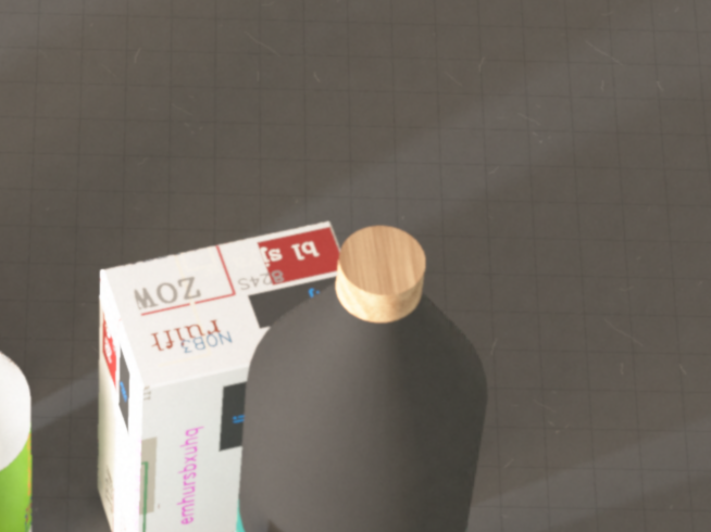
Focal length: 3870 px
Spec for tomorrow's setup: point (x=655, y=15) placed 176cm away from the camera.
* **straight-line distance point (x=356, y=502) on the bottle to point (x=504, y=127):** 42cm
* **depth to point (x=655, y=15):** 183cm
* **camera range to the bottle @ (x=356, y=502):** 139cm
